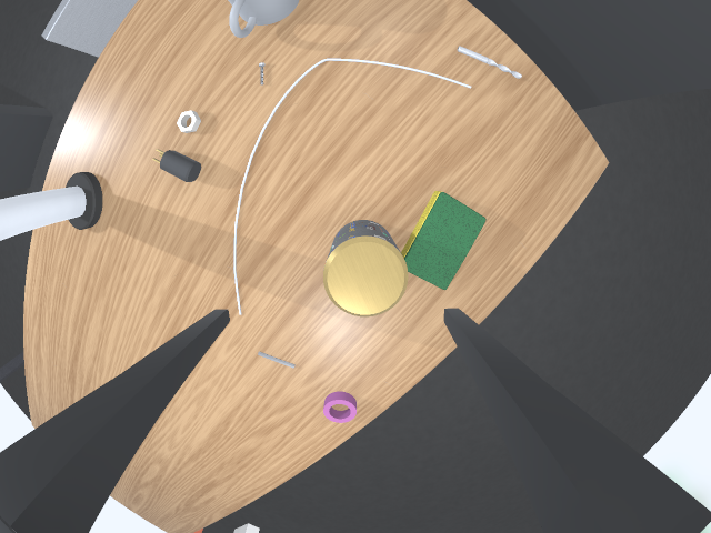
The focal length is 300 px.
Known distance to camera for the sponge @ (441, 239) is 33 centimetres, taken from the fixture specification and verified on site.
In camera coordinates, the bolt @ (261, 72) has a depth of 29.9 centimetres.
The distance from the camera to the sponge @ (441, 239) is 33 centimetres.
